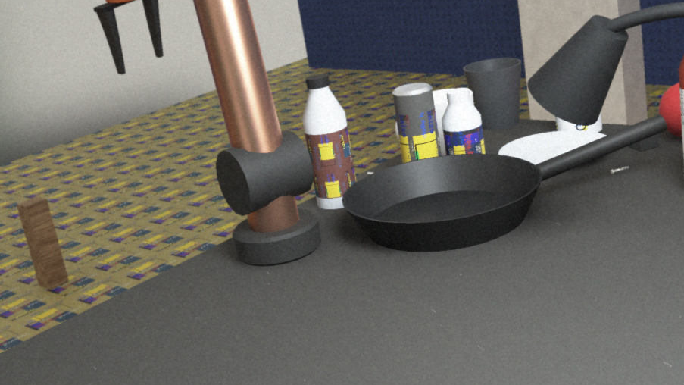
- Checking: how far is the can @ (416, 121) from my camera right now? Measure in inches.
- 49.7 in
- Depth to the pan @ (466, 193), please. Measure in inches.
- 48.7 in
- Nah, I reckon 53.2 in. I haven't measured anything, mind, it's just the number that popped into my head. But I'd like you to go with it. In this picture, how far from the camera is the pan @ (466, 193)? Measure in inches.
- 48.7 in
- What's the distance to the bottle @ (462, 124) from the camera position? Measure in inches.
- 49.9 in
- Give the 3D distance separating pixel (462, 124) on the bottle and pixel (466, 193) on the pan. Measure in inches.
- 3.8 in
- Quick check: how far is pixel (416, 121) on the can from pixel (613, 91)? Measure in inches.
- 107.8 in
